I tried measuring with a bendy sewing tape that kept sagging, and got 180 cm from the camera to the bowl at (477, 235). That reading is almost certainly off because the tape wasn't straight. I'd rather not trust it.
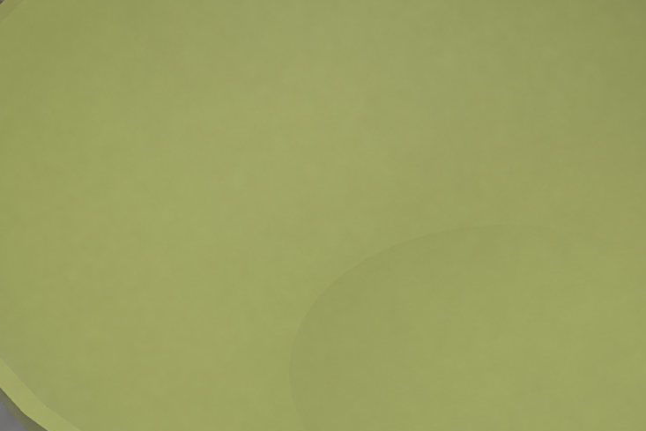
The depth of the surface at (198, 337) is 38 cm.
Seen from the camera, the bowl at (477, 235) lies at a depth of 40 cm.
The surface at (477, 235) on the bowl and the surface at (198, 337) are 6 cm apart.
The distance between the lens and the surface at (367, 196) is 41 cm.
